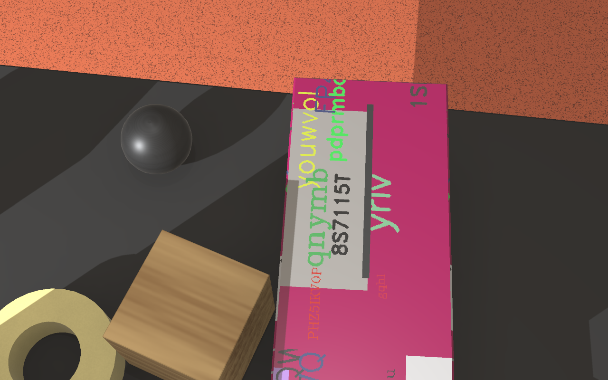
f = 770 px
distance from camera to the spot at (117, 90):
42.2 cm
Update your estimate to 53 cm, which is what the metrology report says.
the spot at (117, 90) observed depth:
53 cm
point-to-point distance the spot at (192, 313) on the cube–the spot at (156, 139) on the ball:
12.1 cm
